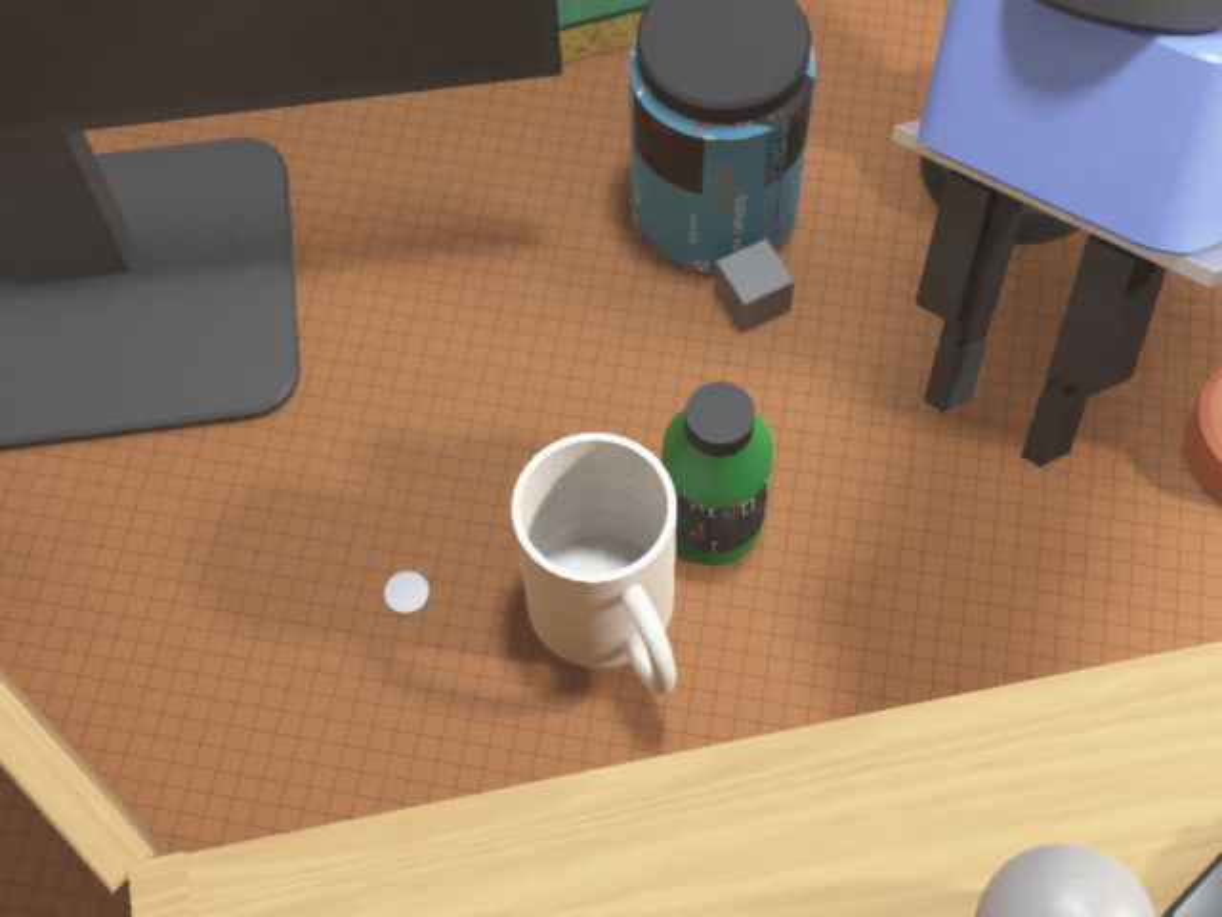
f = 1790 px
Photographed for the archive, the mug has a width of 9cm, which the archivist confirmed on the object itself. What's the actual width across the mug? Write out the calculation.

True size ≈ 9.0 cm (your figure)
Answer: 9.0 cm
